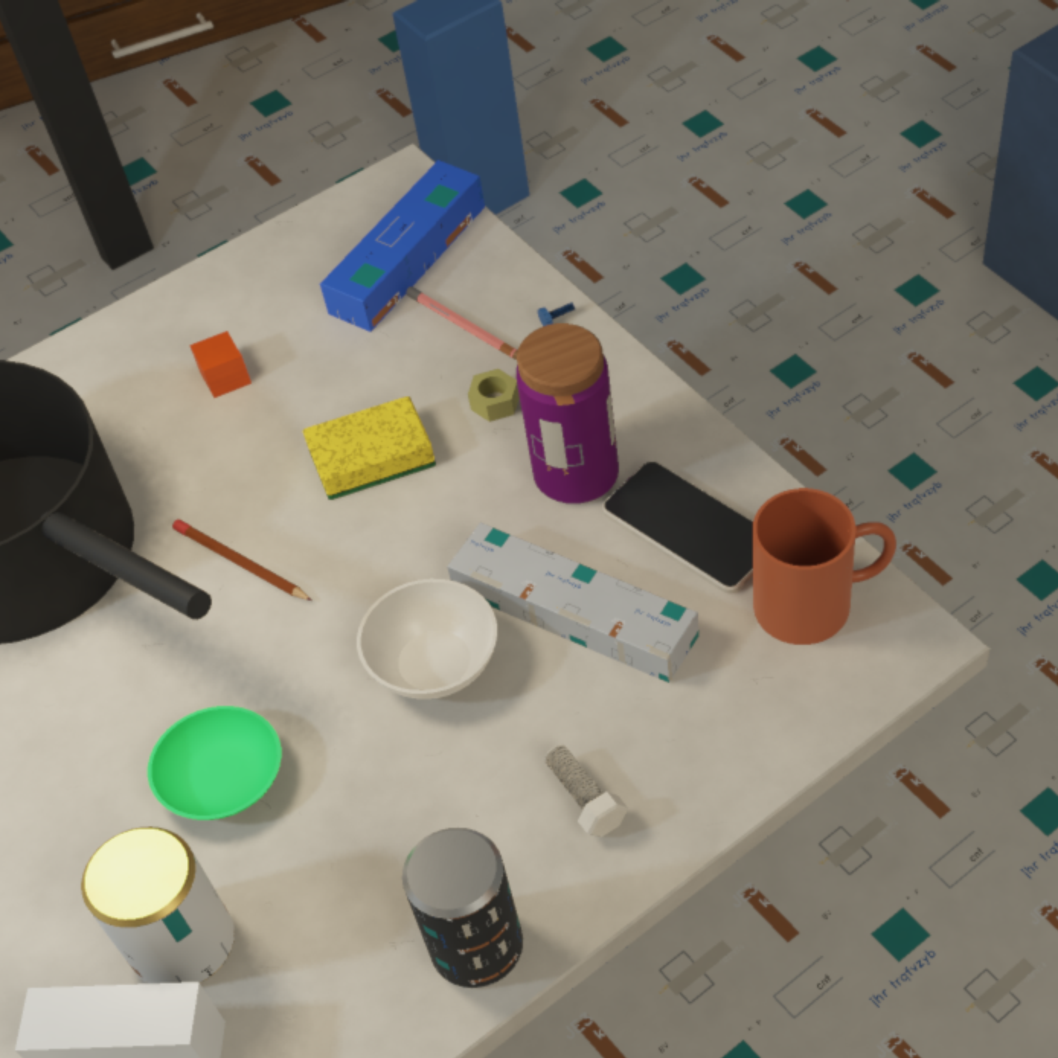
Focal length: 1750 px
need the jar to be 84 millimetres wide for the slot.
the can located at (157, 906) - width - 72 millimetres.
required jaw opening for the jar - 71 millimetres.
